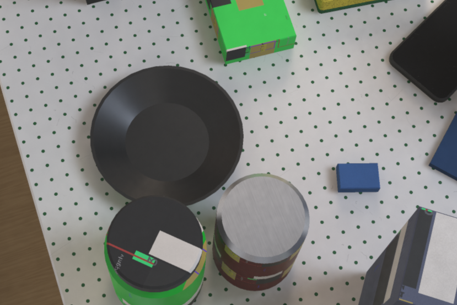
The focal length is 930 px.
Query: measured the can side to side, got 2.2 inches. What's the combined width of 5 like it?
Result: 11 inches.
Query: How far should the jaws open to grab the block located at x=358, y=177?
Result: 0.8 inches.
